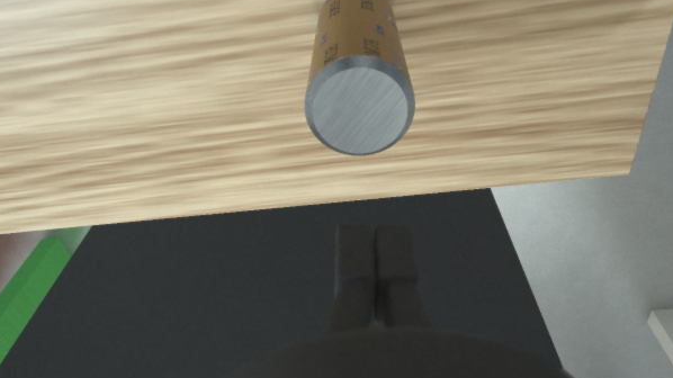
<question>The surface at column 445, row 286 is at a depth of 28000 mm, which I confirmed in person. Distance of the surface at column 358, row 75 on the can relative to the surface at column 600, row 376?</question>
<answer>2196 mm</answer>
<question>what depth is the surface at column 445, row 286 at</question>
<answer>I think there's been a mix-up: it looks like 781 mm, not 28000 mm.</answer>
